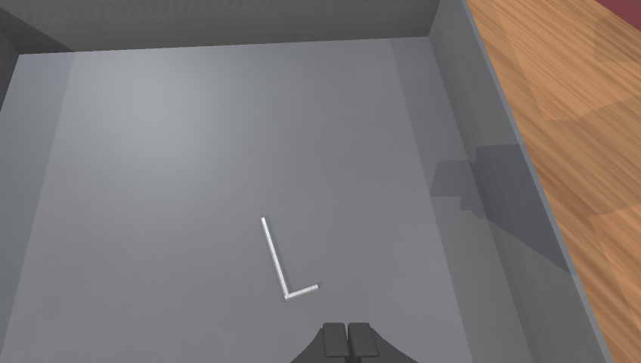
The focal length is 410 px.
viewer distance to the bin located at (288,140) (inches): 10.9
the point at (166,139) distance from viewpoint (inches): 10.8
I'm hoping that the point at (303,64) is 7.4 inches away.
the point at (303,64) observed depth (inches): 12.2
